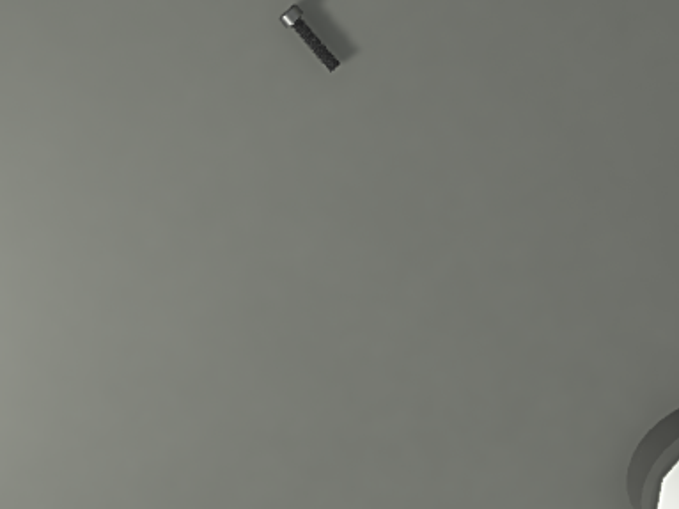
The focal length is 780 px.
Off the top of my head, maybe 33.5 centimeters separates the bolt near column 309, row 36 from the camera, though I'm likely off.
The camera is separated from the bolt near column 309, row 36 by 32.5 centimeters.
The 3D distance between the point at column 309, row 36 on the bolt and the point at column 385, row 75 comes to 3.8 centimeters.
